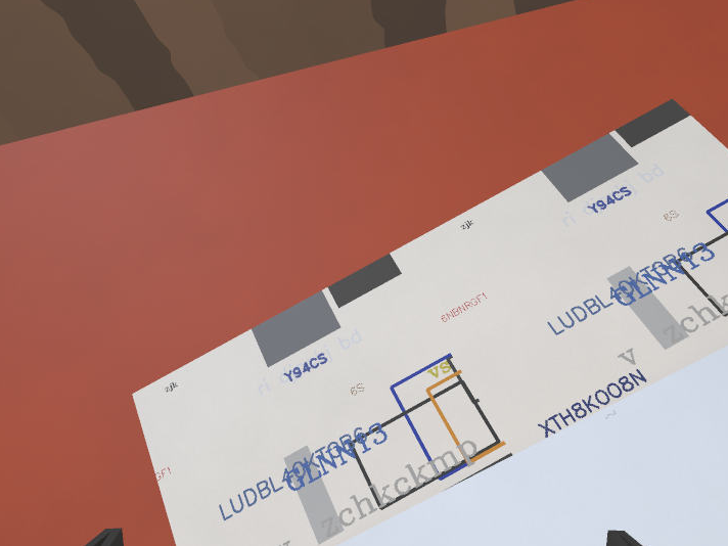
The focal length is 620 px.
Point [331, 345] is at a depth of 20 cm.
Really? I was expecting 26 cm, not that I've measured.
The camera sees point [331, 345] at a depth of 20 cm.
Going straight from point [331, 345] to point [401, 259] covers 4 cm.
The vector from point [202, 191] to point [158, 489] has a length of 11 cm.
